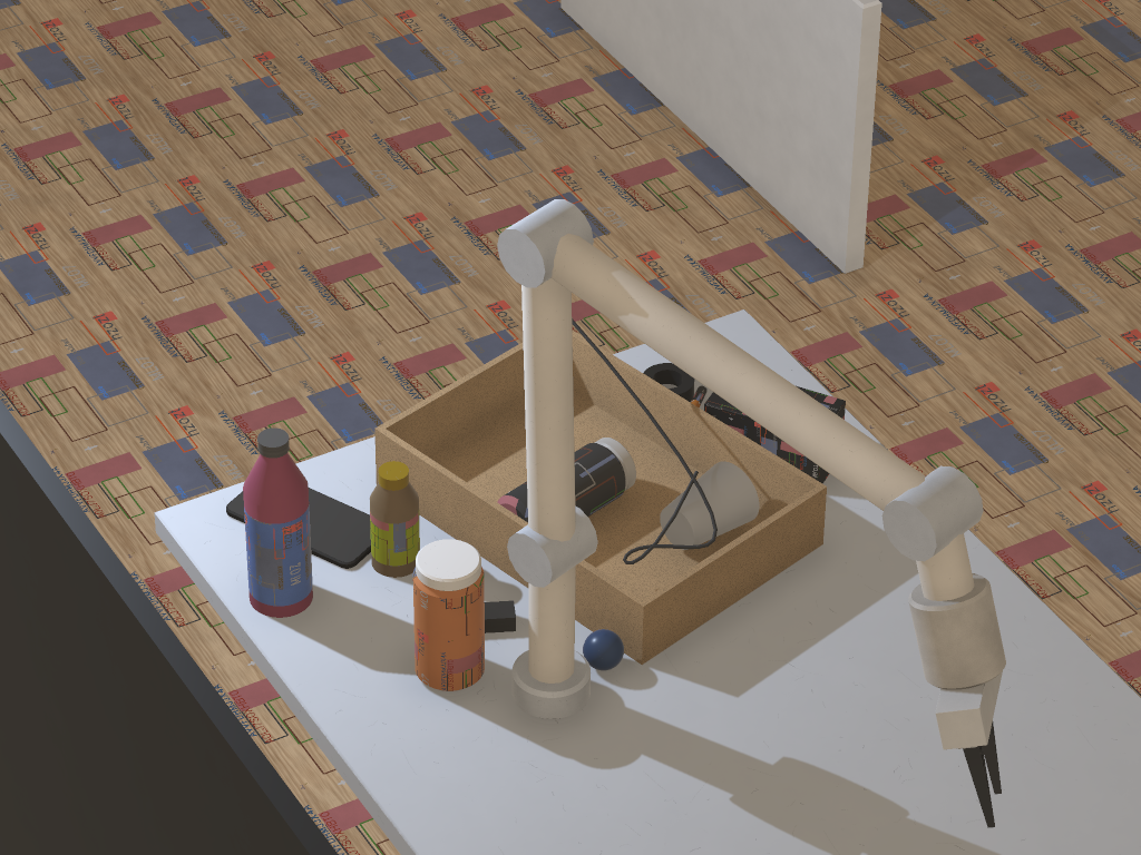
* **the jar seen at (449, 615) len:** 0.15 m
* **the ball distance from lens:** 3.62 m
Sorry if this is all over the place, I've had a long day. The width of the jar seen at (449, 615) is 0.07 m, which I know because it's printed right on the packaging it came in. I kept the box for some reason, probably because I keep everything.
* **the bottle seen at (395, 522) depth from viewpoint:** 3.91 m
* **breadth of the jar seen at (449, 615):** 0.07 m
